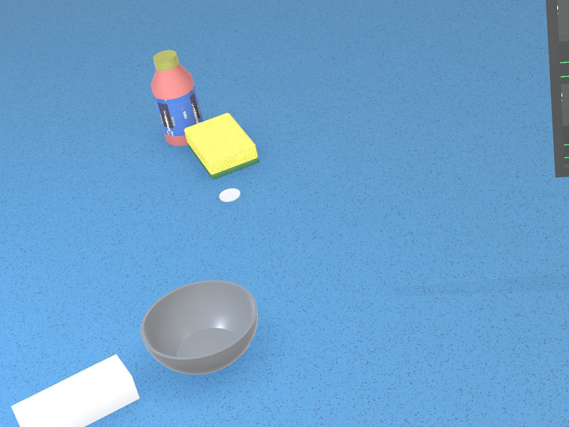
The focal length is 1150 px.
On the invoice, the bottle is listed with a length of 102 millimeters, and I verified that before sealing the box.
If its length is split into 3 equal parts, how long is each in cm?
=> 3.4 centimeters
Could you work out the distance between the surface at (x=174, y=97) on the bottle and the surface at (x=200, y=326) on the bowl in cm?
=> about 38 centimeters
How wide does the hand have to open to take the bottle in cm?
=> about 5.3 centimeters
